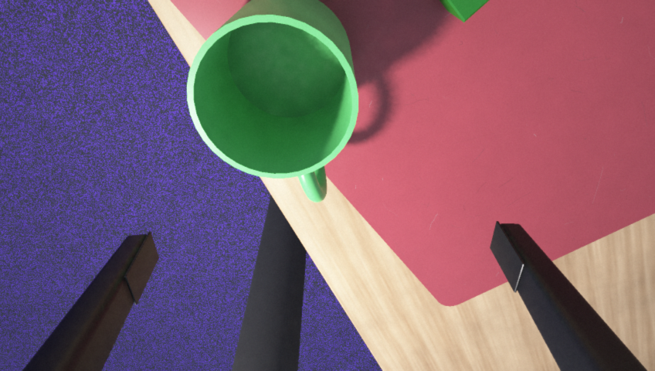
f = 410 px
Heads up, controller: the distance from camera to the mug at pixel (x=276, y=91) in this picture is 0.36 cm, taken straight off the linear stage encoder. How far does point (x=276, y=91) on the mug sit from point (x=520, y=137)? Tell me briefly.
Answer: Around 17.6 cm, point to point.
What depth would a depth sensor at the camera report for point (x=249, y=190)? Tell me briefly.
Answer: Maybe 128.3 cm.
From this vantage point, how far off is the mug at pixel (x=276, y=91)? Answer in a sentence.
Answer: Roughly 27.3 cm. The 0.36 cm figure must have the wrong number or unit.
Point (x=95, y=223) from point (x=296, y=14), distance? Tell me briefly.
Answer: About 140.6 cm.
